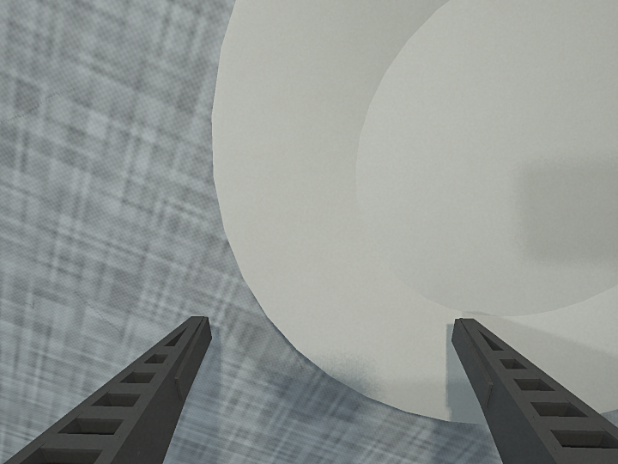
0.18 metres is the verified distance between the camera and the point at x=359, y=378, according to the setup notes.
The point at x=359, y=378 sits 0.18 metres from the camera.
